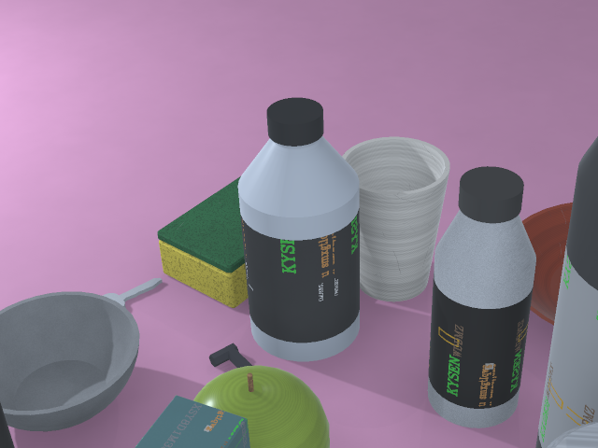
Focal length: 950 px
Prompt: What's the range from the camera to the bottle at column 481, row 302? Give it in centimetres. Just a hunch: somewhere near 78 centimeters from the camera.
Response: Approx. 46.1 centimeters

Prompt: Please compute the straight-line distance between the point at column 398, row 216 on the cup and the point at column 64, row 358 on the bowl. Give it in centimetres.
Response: Approx. 21.6 centimeters

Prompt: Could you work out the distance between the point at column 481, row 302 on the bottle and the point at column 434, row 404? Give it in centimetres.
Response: Approx. 8.7 centimeters

